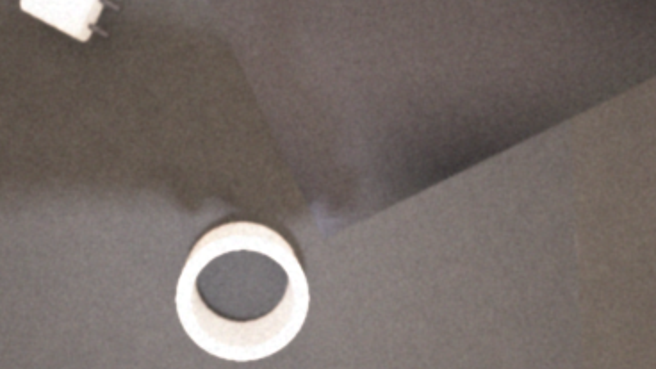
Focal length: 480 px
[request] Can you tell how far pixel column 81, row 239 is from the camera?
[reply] 346 millimetres
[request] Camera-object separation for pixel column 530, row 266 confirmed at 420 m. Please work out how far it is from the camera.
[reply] Roughly 419 millimetres. The 420 m figure must have the wrong number or unit.
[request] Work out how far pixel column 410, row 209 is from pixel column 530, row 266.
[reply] 115 millimetres
